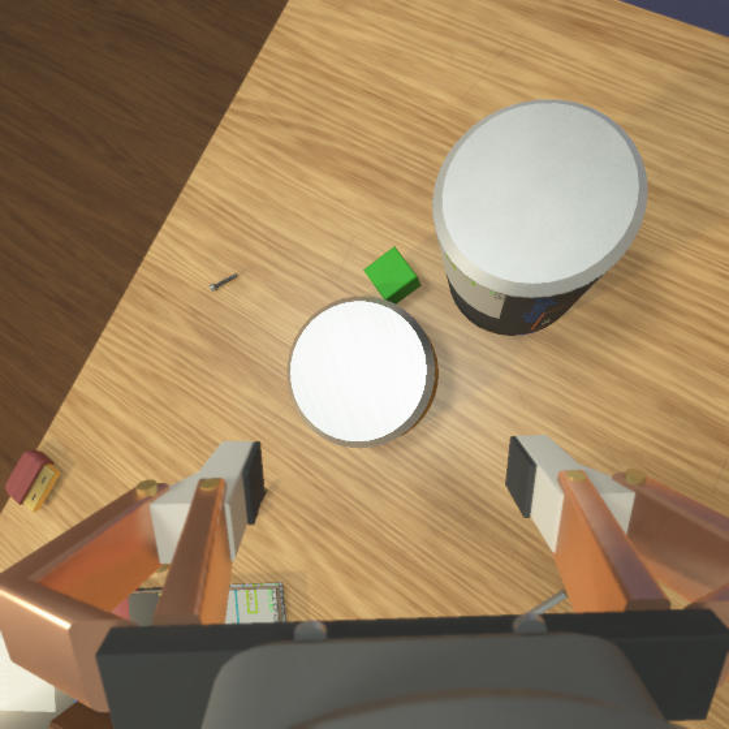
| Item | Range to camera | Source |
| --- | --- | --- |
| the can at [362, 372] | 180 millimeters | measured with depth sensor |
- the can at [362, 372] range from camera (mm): 180
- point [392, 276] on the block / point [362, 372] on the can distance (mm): 42
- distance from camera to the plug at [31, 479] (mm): 235
